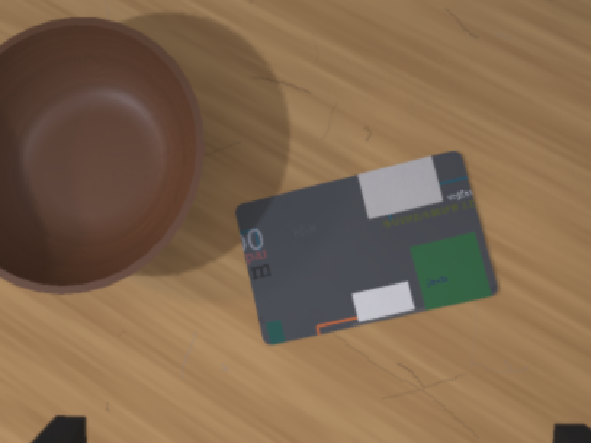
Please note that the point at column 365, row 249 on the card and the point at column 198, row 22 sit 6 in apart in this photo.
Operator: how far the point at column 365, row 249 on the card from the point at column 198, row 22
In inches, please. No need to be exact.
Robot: 6
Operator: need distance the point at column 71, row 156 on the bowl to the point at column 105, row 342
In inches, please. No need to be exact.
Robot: 4
